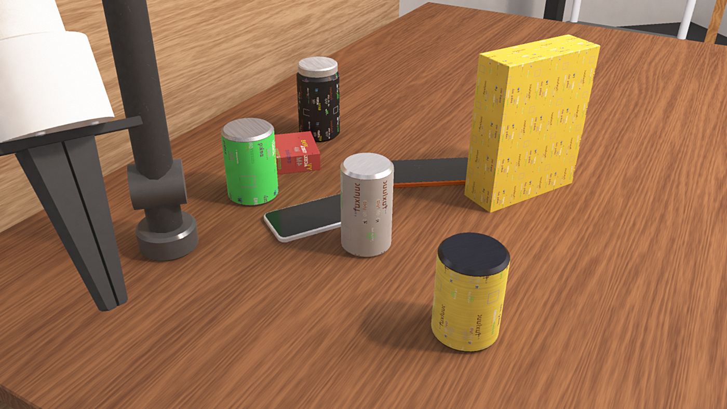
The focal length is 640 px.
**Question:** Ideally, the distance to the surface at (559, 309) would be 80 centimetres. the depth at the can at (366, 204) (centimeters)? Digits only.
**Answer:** 78.5

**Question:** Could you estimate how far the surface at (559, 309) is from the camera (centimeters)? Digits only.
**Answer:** 74.9

